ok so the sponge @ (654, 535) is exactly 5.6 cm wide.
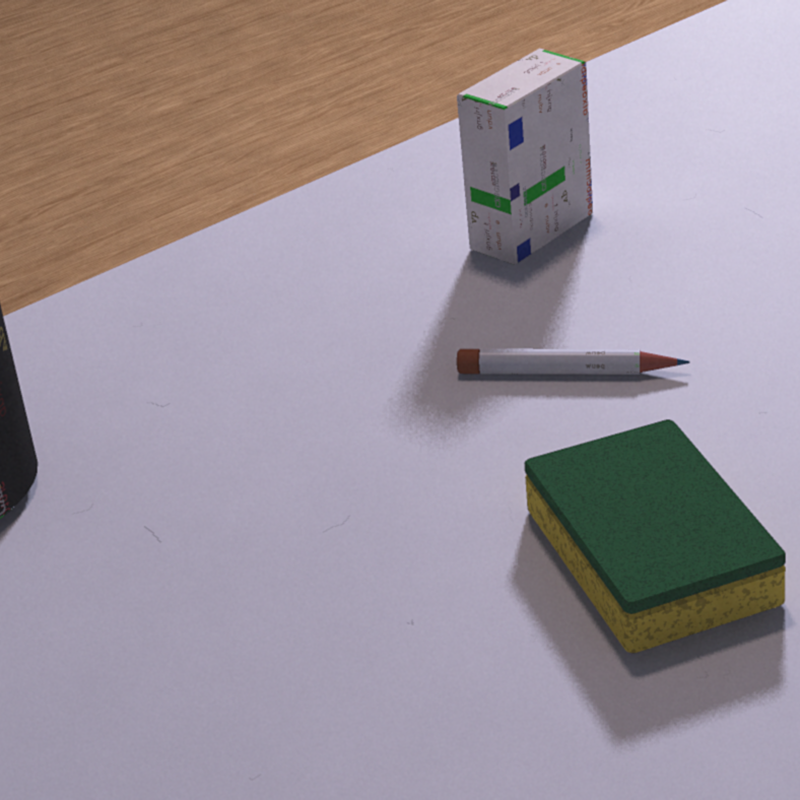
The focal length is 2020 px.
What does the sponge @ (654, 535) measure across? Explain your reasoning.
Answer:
True size = 5.6 cm (your figure)
There's nothing to calculate: the width is 5.6 cm.
